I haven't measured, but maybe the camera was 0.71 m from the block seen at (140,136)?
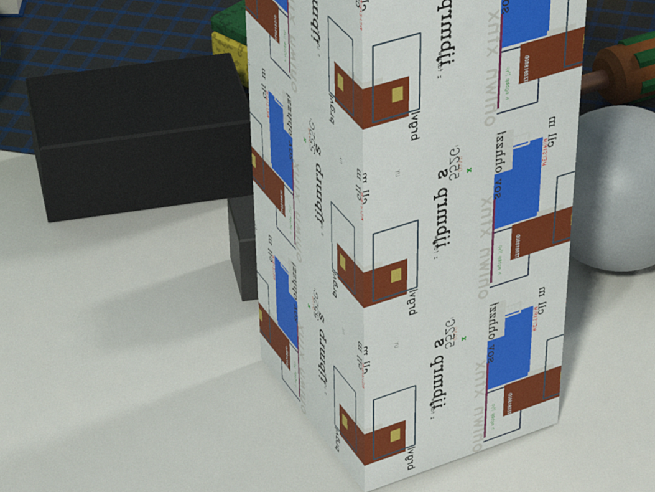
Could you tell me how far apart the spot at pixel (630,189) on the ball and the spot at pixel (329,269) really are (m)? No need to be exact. Close to 0.13 m.
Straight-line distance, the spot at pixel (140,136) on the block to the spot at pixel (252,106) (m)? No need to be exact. I'd say 0.12 m.
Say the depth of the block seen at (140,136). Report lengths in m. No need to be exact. Roughly 0.72 m.
